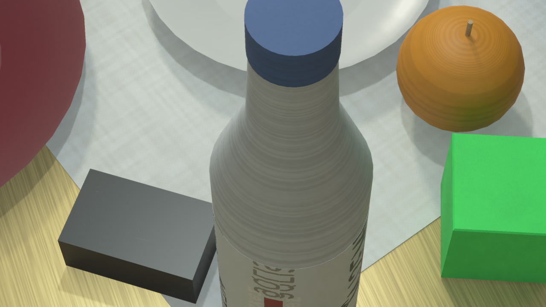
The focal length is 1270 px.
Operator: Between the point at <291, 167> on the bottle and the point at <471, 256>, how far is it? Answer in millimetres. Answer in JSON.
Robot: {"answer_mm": 172}
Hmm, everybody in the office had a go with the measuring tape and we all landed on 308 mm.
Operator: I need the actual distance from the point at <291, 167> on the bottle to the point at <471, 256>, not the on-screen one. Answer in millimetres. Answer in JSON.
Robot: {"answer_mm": 308}
